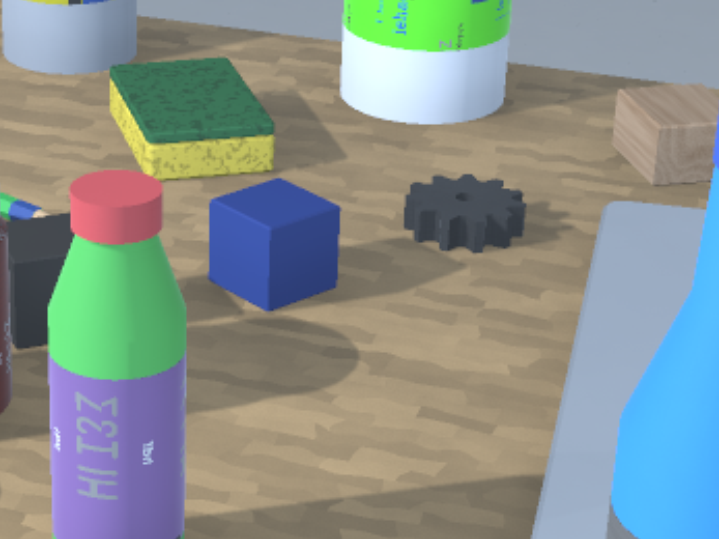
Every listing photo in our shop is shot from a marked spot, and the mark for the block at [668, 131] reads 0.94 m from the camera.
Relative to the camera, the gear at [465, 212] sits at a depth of 0.883 m.
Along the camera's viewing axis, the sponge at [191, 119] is 0.939 m out.
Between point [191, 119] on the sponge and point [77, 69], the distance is 0.131 m.
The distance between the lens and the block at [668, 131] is 0.94 m.
